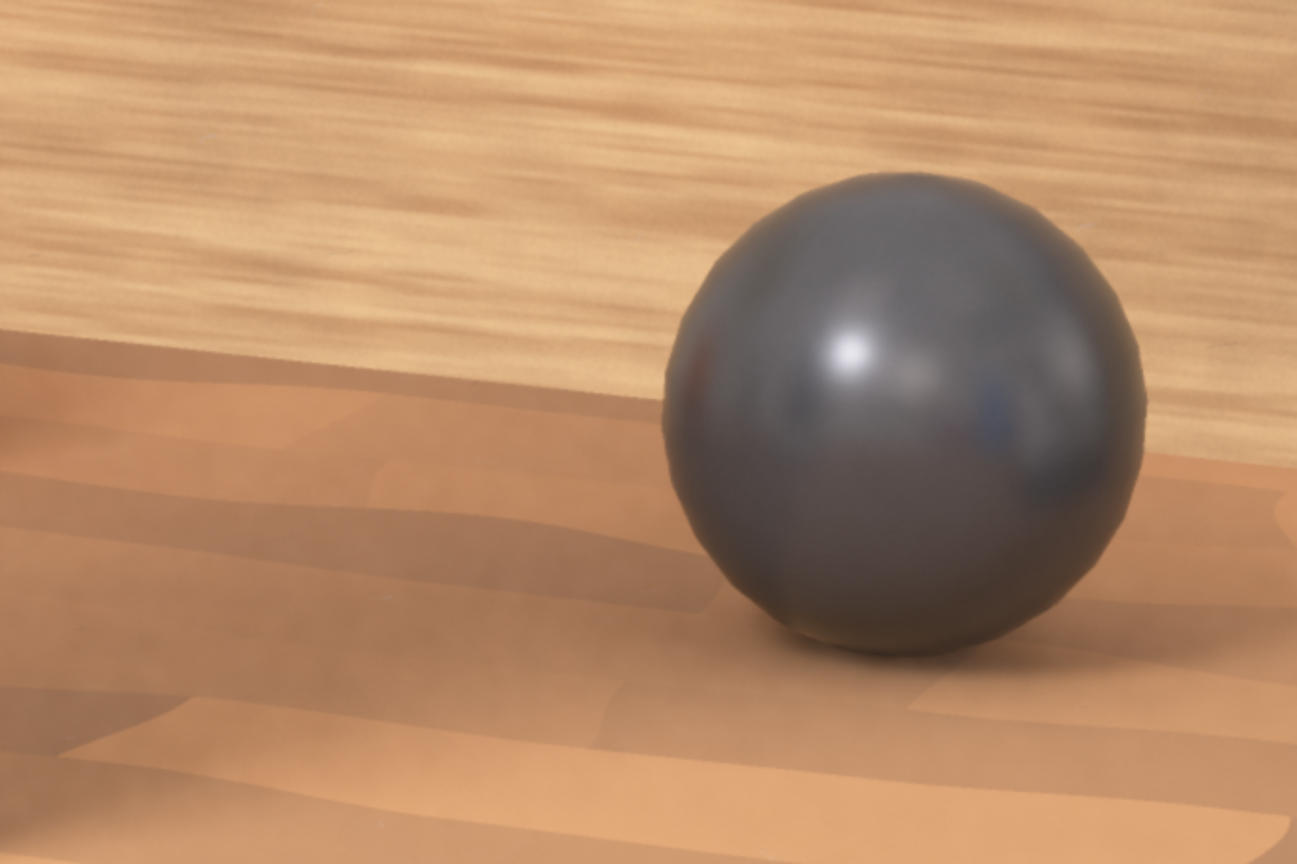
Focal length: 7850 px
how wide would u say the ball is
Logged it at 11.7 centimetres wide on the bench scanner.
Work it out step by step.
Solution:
Physical size = 11.7 cm (your figure)
No estimate is needed, so the answer is 11.7 cm.
